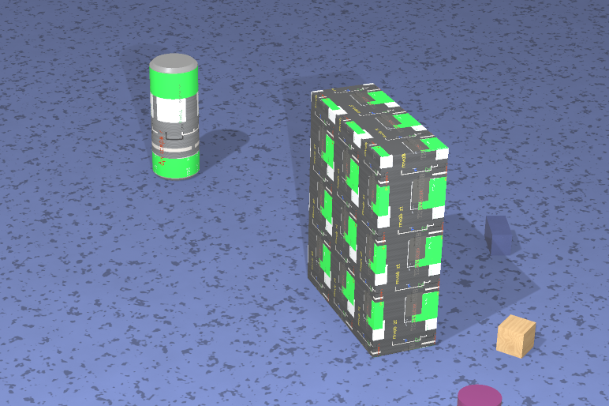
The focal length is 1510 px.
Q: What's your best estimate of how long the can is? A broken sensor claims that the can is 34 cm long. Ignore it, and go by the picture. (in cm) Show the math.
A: Depth ~ 167.3 cm
Edge pixels: (173, 53), (176, 180)
Span in pixels = sqrt((176 - 173)**2 + (180 - 53)**2) = 127 px
Physical span = depth * span in pixels / focal length = 167.3 * 127 / 1510 = 14.1 cm
